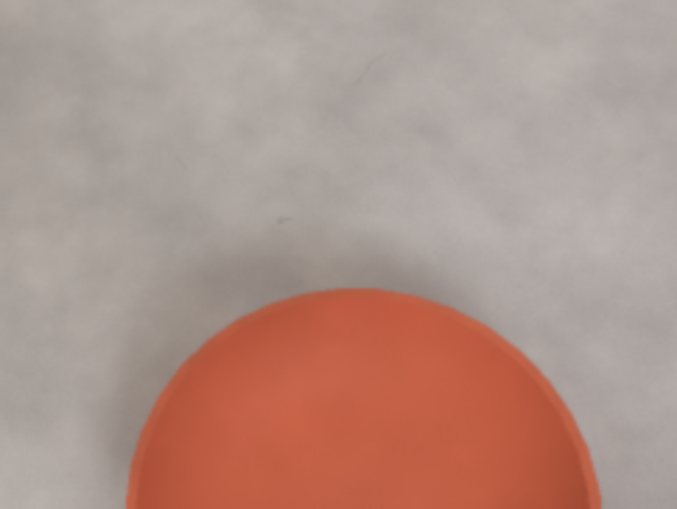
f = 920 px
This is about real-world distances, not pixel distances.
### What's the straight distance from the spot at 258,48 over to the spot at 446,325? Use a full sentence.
Measured in 3D, the distance from the spot at 258,48 to the spot at 446,325 is 0.147 m.

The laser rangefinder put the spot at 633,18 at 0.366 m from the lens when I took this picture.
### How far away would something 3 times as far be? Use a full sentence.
That comes to 1.098 m.

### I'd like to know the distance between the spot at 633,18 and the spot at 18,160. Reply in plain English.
Straight-line distance, the spot at 633,18 to the spot at 18,160: 0.236 m.

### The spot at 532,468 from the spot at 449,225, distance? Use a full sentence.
The vector from the spot at 532,468 to the spot at 449,225 has a length of 0.092 m.

